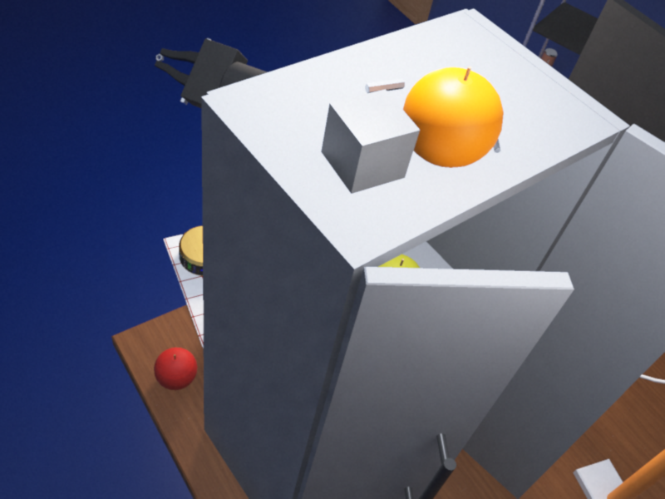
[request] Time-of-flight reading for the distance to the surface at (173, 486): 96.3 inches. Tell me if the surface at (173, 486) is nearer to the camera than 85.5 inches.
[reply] no
